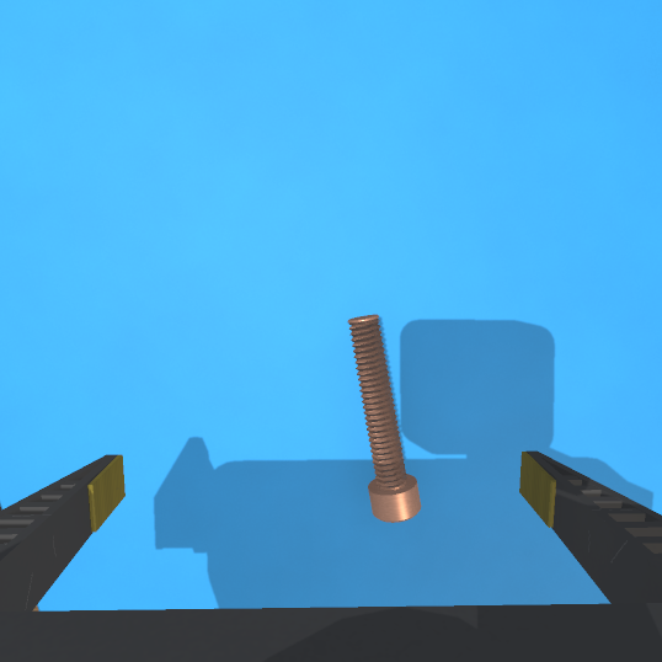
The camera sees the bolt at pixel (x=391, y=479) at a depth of 7.3 inches.
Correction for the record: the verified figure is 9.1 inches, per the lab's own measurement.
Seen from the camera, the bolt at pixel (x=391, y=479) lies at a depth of 9.1 inches.
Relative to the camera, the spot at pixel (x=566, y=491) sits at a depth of 5.6 inches.
